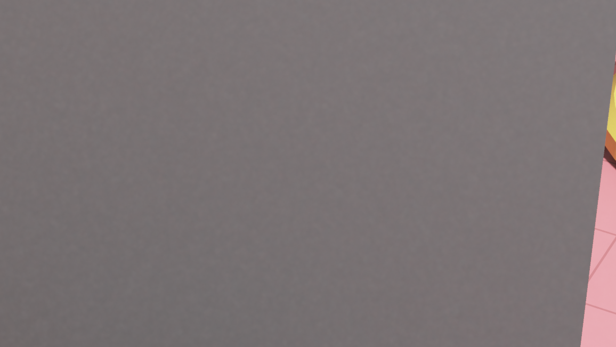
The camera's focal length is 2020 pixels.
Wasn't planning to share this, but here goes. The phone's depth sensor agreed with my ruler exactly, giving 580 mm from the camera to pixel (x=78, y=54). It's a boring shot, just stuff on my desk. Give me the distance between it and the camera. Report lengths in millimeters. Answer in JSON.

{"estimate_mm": 580}

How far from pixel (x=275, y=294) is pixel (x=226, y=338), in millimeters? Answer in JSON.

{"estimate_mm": 24}

